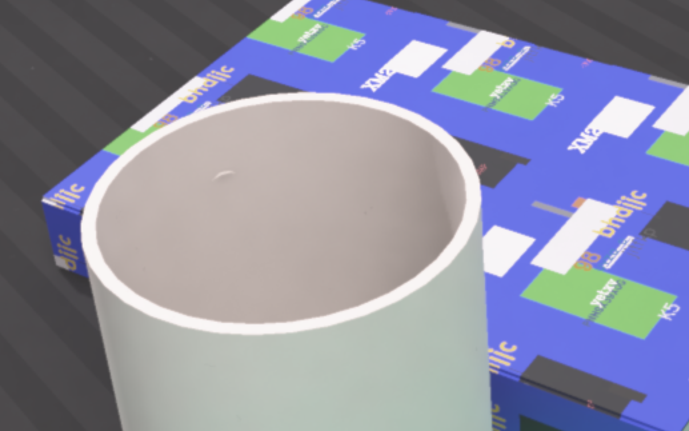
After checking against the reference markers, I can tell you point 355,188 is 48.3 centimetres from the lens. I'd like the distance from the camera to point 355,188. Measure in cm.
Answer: 48.3 cm
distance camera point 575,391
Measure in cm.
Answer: 50.5 cm
